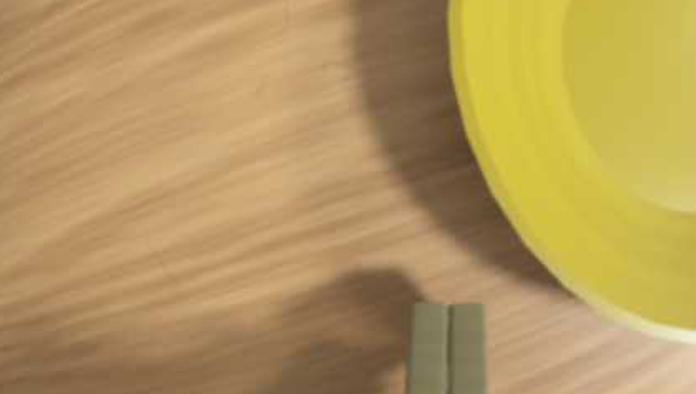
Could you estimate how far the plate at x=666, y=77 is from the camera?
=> About 0.118m.
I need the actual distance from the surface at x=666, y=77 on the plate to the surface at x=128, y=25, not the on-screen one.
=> Looks like 0.155m.
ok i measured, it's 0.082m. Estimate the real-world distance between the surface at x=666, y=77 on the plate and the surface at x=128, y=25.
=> 0.082m, going by the figure you gave.
